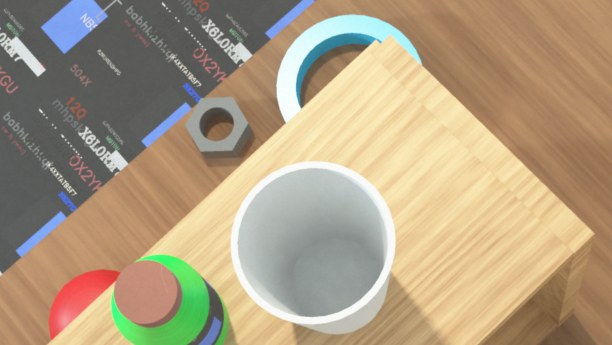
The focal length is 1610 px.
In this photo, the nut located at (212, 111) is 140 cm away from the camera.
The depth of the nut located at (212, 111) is 140 cm.
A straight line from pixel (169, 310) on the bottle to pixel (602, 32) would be 61 cm long.
